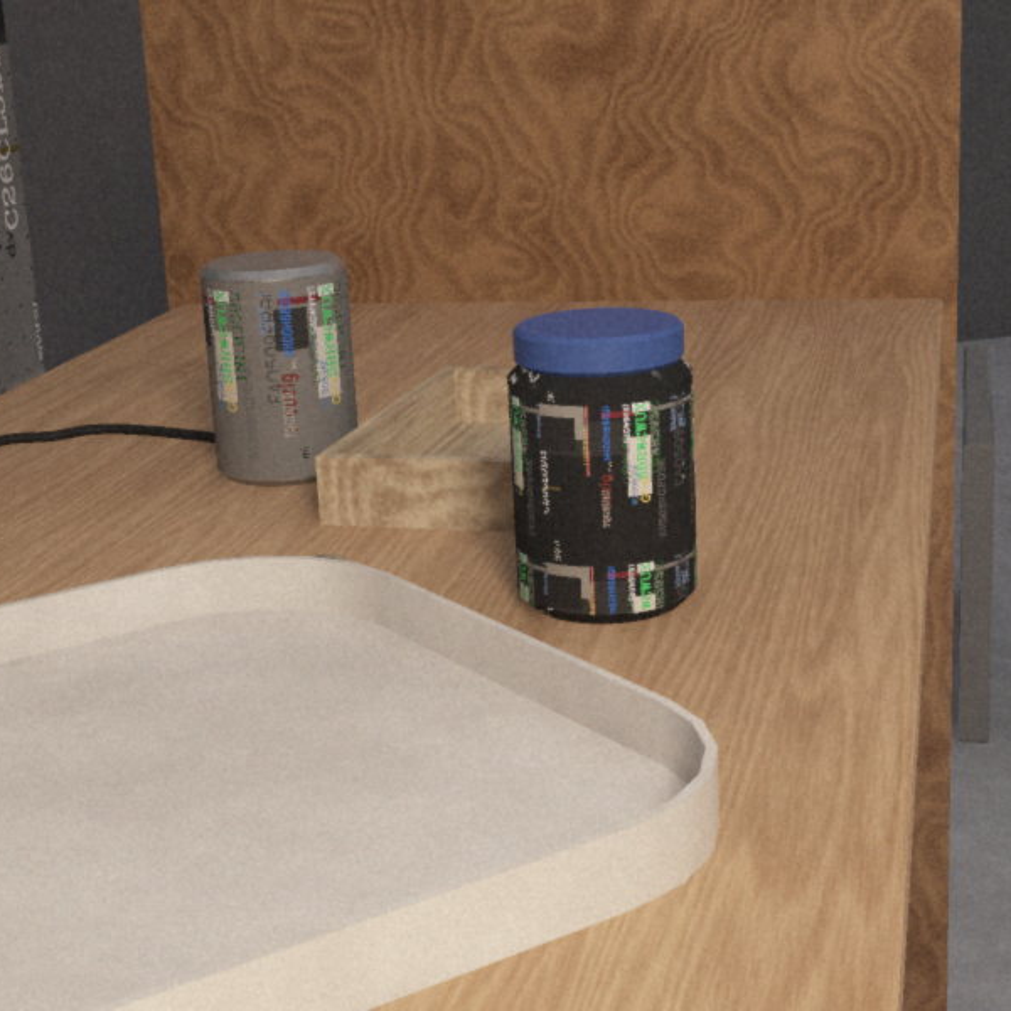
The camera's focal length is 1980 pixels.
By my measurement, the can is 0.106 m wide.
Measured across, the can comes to 0.106 m.
